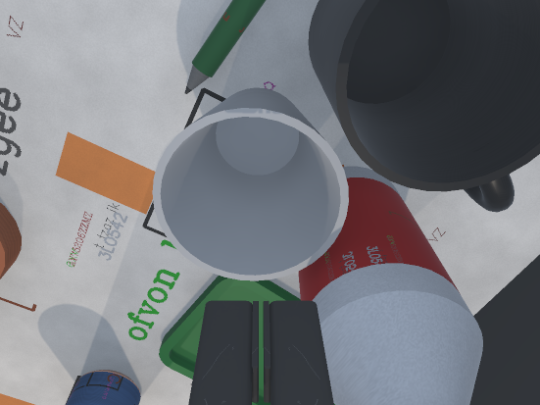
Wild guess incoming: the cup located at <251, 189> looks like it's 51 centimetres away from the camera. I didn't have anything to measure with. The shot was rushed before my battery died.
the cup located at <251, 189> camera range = 21.2 centimetres
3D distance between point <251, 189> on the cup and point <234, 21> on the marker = 8.4 centimetres
